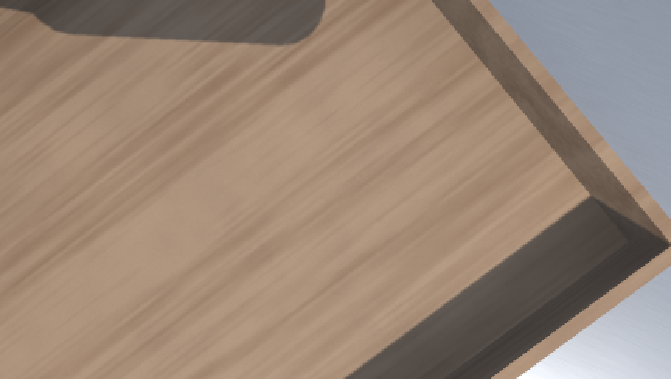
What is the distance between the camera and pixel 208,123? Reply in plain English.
About 29.2 cm from the camera.
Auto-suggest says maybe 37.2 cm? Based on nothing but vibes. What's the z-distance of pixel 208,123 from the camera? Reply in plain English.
I'd say 29.2 cm.
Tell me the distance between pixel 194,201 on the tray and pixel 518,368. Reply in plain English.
Roughly 14.6 cm in a straight line.
